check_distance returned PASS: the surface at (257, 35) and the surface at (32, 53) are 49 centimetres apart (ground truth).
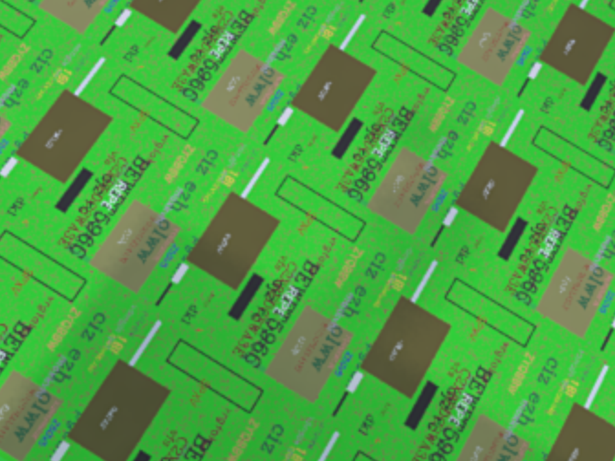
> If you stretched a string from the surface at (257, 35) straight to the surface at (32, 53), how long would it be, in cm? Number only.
49
